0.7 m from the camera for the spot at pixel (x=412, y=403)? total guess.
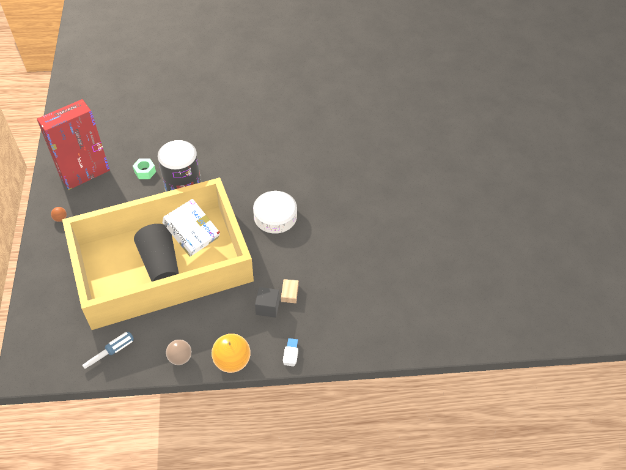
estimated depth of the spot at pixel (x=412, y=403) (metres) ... 2
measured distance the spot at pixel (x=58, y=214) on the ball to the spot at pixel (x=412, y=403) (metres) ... 1.1
